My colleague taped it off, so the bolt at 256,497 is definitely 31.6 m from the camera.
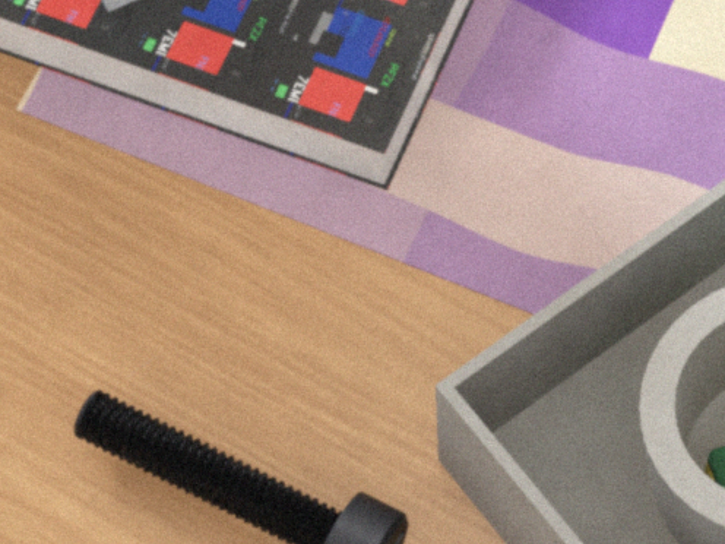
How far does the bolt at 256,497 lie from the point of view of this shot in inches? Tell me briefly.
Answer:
That 31.6 m doesn't fit this picture. I'd estimate 31.6 inches.
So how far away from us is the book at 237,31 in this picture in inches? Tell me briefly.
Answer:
Roughly 34.5 inches.
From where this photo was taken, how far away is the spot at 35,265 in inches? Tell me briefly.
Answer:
I'd say 34.4 inches.
